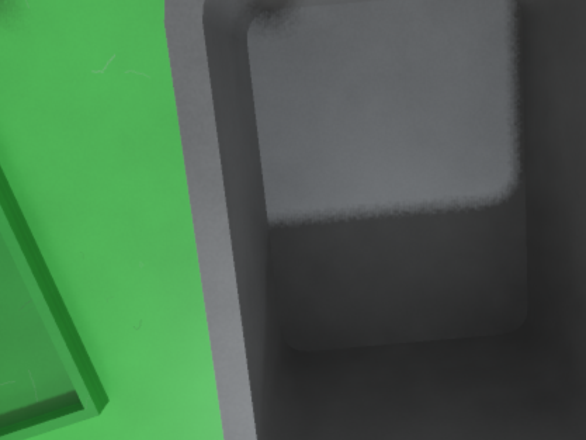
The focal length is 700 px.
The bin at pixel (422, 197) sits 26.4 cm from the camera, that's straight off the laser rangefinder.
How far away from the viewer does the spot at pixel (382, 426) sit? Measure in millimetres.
210 mm
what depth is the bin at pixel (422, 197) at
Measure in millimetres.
264 mm
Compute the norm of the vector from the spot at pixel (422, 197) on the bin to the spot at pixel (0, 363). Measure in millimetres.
179 mm
